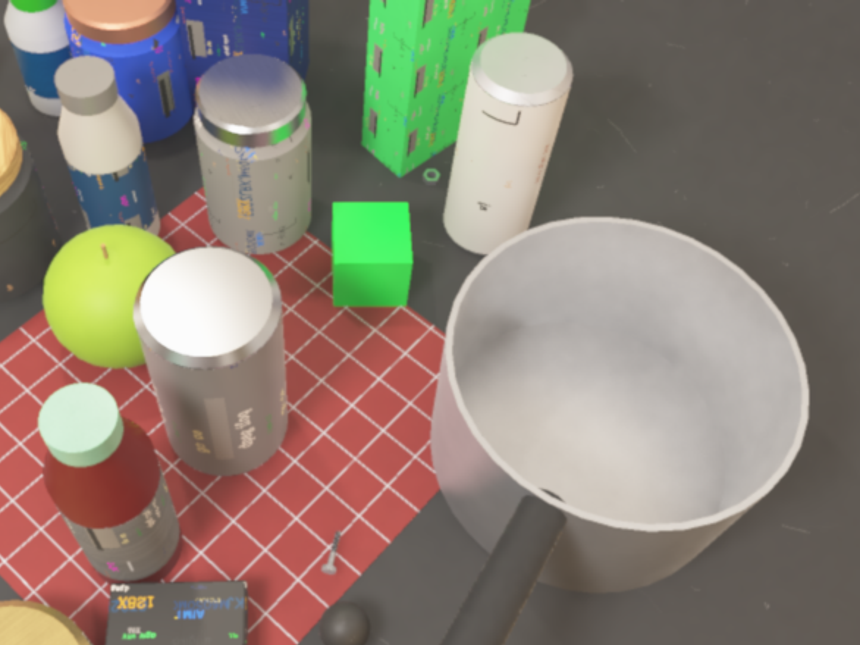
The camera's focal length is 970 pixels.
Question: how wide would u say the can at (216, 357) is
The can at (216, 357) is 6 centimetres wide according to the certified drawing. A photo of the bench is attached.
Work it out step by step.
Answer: Real span = 6.0 cm, as given
No estimate is needed, so the answer is 6.0 cm.
